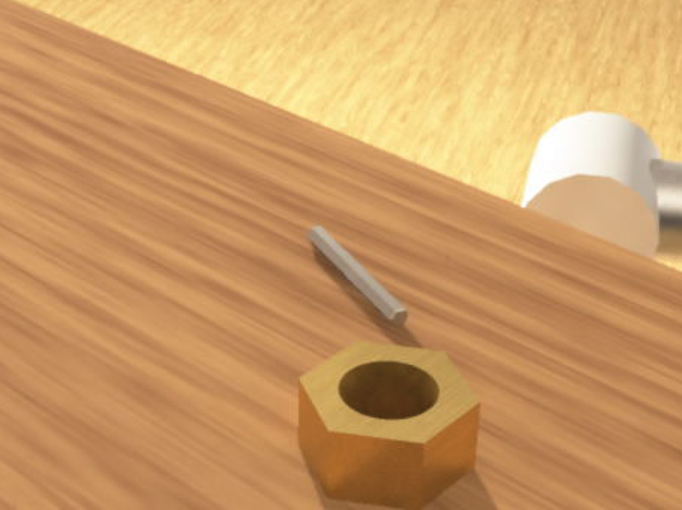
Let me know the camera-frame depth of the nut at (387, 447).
0.271 metres
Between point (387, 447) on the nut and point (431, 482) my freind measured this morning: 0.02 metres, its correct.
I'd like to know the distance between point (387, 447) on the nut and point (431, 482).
0.02 metres
